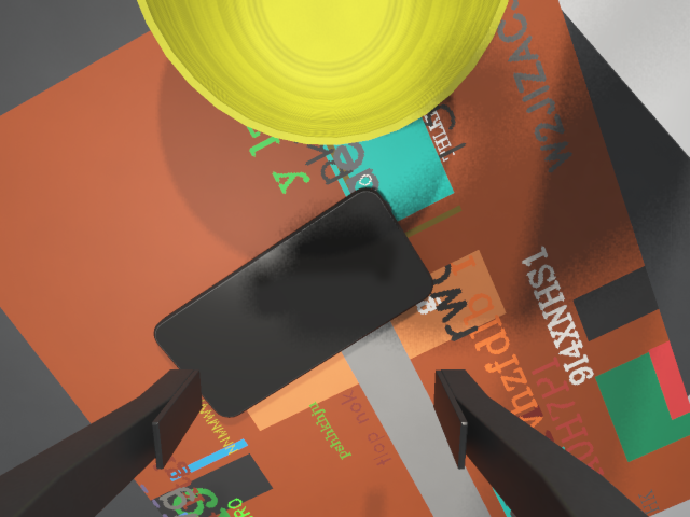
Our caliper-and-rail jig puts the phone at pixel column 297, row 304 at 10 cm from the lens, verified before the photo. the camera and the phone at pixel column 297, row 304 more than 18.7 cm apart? No
